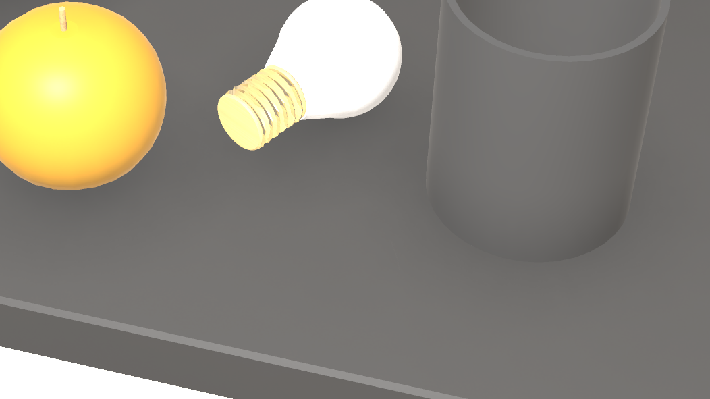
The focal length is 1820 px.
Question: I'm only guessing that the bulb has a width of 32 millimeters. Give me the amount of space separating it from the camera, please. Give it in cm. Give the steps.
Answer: Physical span: about 4.4 cm
Opposite edges: (288, 16), (323, 118)
Span in the image = sqrt((323 - 288)^2 + (118 - 16)^2) = 108 px
Distance = focal length * physical span / span in the image = 1820 * 4.4 / 108 = 74.1 cm
